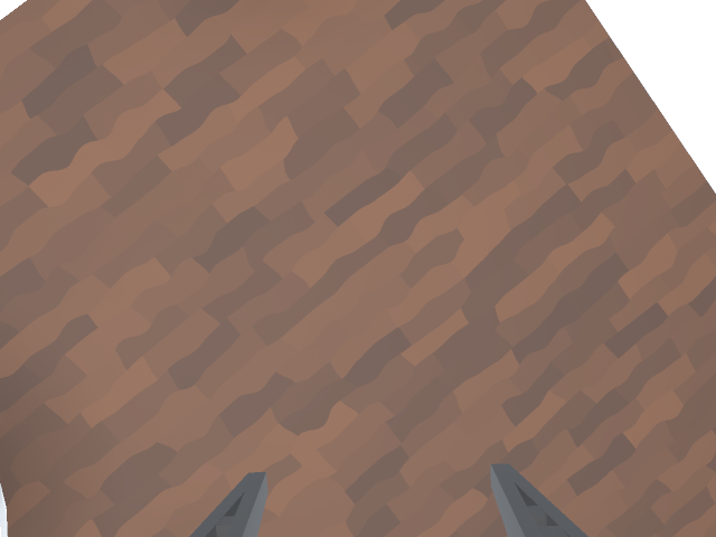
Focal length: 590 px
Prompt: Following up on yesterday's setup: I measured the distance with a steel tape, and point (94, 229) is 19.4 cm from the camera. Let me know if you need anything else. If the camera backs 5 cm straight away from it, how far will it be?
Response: 24.4 cm

